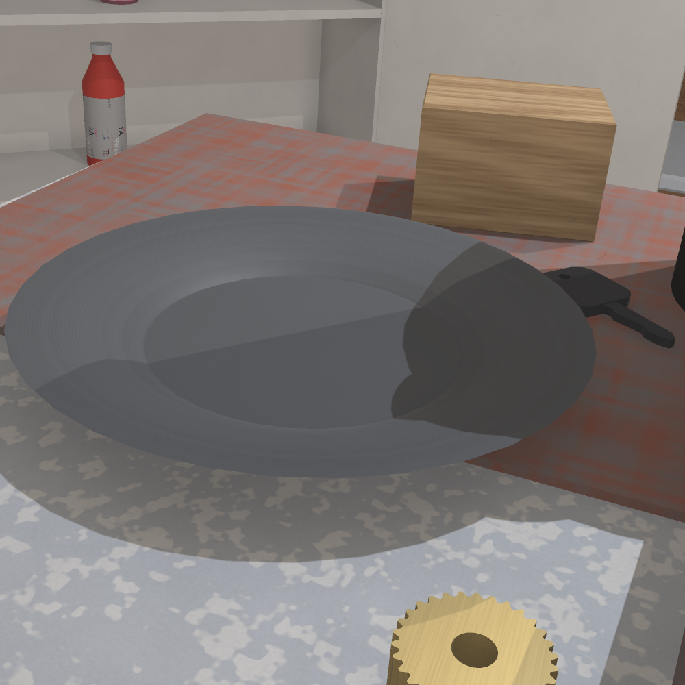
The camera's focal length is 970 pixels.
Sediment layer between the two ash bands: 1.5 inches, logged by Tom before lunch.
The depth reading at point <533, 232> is 14 inches.
